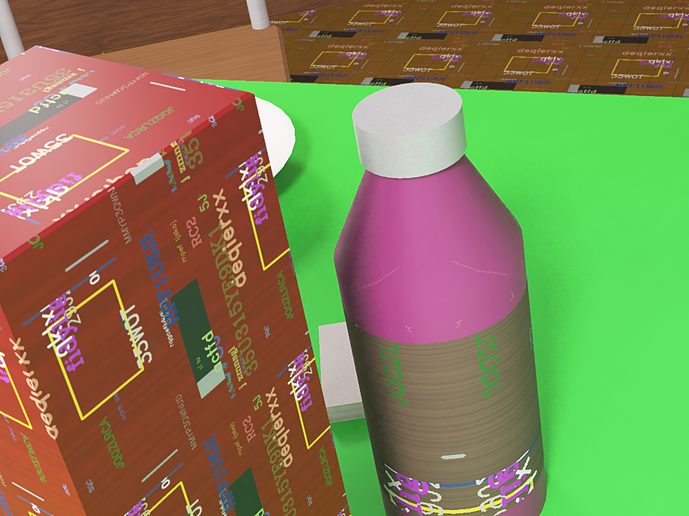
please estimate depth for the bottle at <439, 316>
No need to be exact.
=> 33 centimetres
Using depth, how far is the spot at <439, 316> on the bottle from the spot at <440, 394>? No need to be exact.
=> 3 centimetres
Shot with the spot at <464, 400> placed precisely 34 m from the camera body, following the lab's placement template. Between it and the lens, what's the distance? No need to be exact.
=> Roughly 34 centimetres. The 34 m figure must have the wrong number or unit.
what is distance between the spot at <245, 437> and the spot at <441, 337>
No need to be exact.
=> 8 centimetres
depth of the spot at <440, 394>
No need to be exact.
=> 34 centimetres
